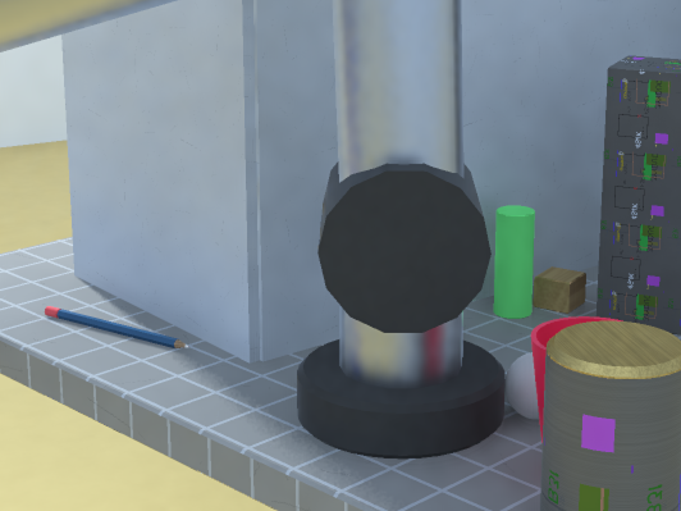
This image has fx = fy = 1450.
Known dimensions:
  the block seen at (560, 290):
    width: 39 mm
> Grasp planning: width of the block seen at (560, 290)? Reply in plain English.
According to the information above, 39 mm.
